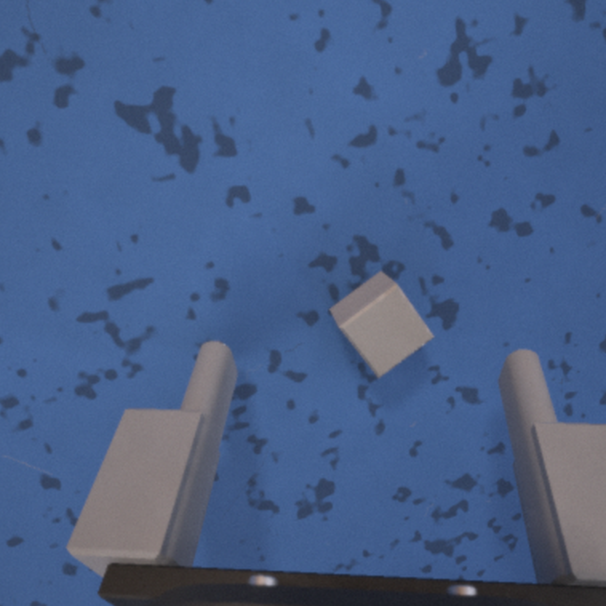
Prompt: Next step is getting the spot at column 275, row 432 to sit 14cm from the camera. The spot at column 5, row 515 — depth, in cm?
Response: ~16cm

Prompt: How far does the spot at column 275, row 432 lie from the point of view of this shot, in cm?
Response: ~16cm

